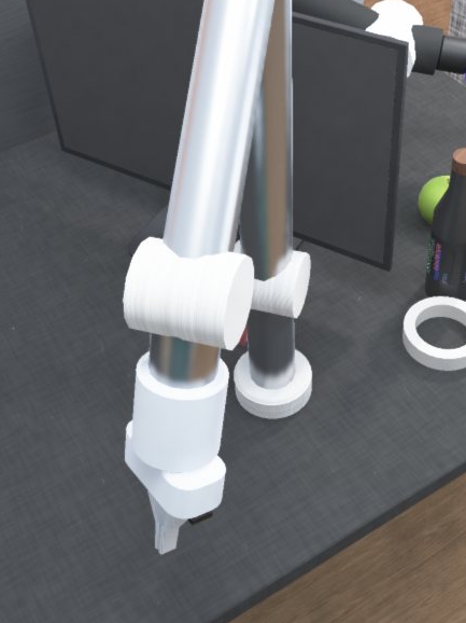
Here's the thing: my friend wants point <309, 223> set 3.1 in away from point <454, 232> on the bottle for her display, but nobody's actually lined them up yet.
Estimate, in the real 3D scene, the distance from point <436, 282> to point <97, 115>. Around 20.5 in, point to point.
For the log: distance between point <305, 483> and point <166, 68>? Roughly 21 in in a straight line.
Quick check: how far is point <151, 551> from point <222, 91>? Straight line: 21.9 in.
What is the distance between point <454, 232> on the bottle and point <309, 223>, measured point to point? They're about 7.3 in apart.
